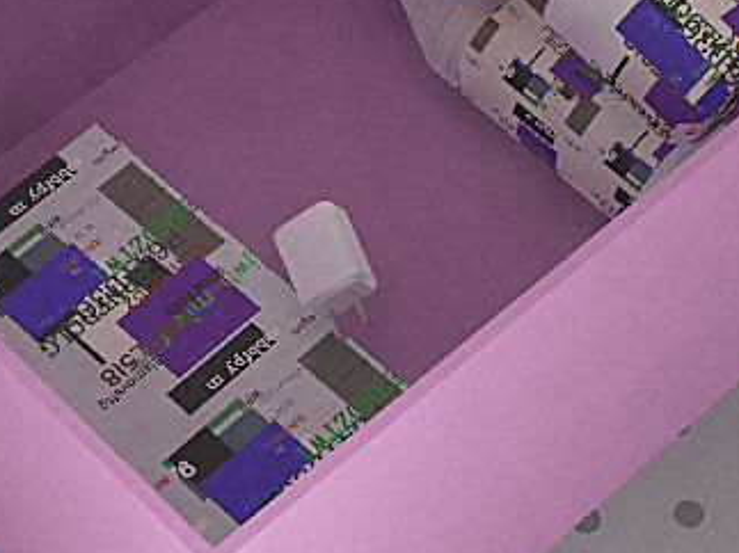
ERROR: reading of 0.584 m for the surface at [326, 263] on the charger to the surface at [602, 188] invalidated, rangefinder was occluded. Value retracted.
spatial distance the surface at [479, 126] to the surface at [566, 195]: 0.051 m
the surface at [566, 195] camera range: 1.104 m
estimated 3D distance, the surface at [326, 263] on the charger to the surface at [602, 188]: 0.124 m
